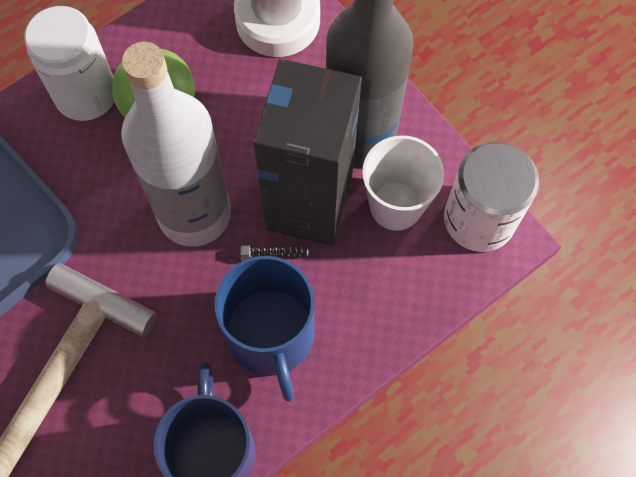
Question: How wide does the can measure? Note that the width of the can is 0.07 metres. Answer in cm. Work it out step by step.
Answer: Real size = 7.0 cm, as given
So the width is 7.0 cm.
